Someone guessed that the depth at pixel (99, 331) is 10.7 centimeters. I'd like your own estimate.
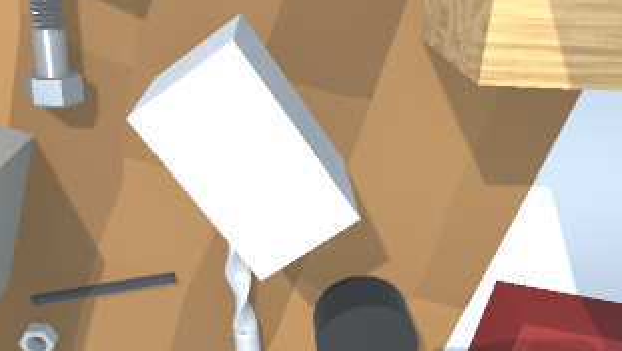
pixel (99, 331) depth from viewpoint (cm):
20.3
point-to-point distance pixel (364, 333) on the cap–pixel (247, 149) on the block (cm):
7.4
